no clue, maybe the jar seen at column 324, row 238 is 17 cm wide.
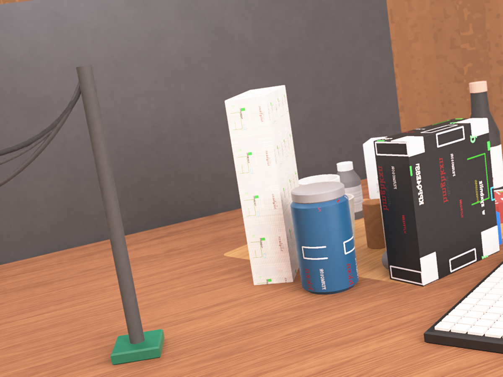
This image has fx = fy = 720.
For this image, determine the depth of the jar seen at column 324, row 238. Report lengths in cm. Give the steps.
Physical size ~ 8.0 cm
Edges: (295, 242), (352, 234)
Size in pixels = sqrt((352 - 295)**2 + (242 - 234)**2) = 58 px
Depth = focal length * physical size / size in pixels = 720 * 8.0 / 58 = 99.3 cm
